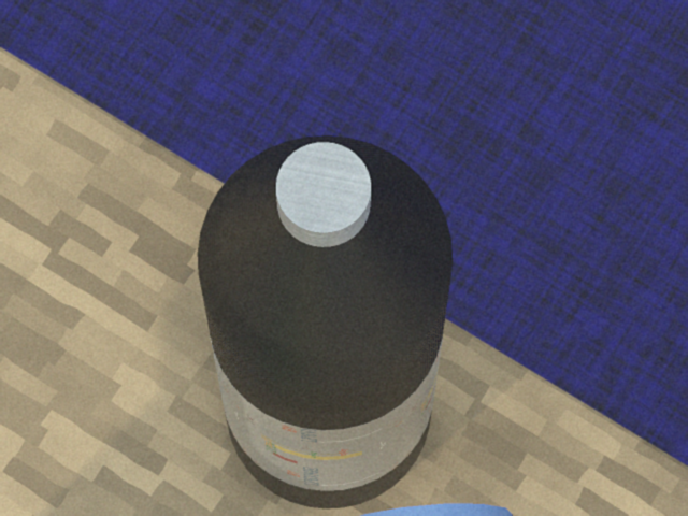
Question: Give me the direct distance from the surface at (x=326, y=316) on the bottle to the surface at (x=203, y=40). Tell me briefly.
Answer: 1.263 metres or so.

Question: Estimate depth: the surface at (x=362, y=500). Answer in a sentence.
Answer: That's 1.119 metres.

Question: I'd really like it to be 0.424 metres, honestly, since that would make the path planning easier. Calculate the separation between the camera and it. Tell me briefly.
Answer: About 1.119 metres from the camera.

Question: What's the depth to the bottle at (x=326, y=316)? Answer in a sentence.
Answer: The depth is 0.878 metres.

